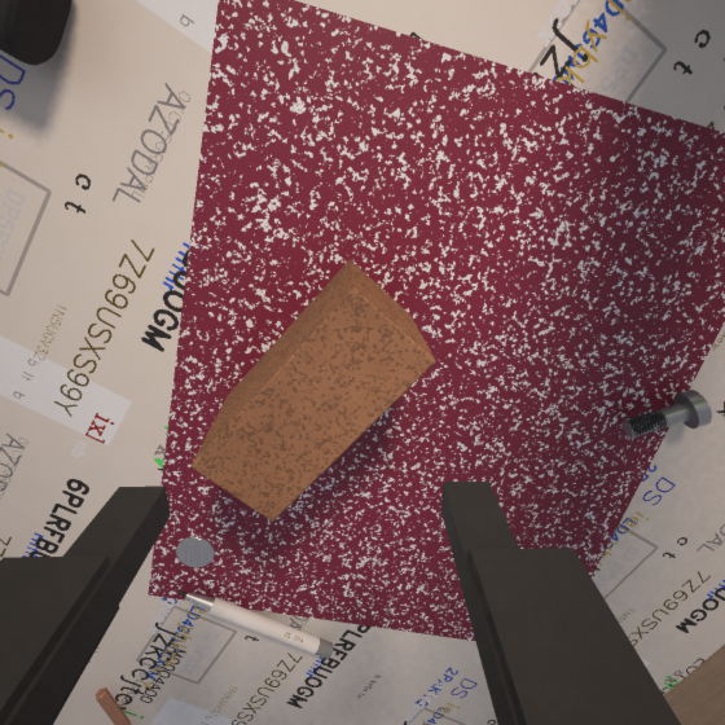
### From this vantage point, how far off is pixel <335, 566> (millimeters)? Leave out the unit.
338

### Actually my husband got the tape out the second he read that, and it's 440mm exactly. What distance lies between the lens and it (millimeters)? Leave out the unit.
440

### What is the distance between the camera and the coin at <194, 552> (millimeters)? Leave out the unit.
423

